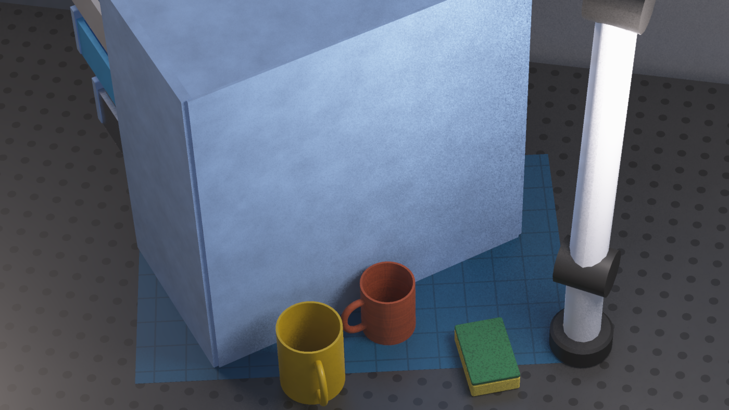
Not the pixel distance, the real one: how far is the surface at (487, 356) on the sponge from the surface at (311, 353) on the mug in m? 0.25 metres
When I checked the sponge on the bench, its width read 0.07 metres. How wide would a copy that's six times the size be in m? 0.42 metres
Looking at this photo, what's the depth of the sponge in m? 2.86 metres
